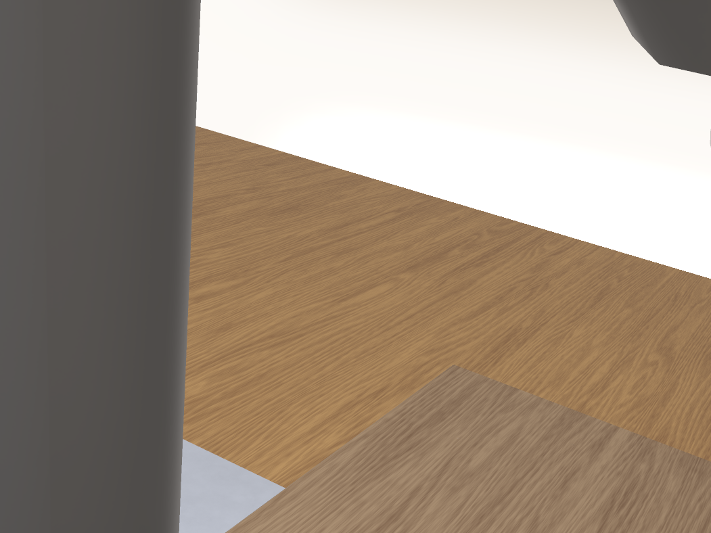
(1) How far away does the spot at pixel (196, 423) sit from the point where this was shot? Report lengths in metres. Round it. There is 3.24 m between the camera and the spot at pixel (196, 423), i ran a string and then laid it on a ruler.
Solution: 3.24 m
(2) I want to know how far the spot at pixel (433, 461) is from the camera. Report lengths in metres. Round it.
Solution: 1 m
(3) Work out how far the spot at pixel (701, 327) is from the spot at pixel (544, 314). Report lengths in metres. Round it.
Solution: 0.9 m
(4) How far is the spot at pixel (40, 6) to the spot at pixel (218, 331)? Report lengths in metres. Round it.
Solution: 3.74 m
